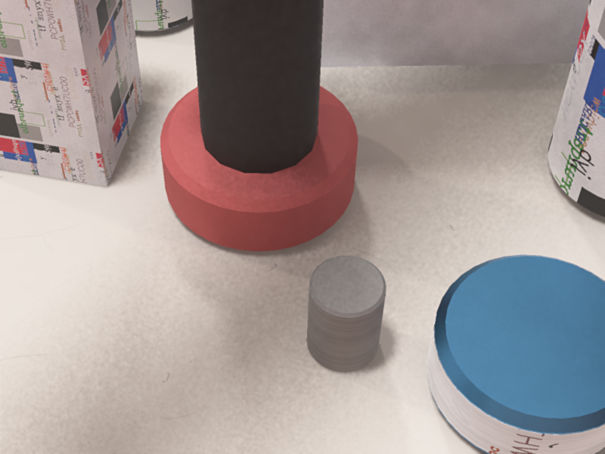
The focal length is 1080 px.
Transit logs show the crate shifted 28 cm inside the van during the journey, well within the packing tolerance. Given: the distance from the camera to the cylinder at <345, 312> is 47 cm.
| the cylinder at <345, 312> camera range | 47 cm |
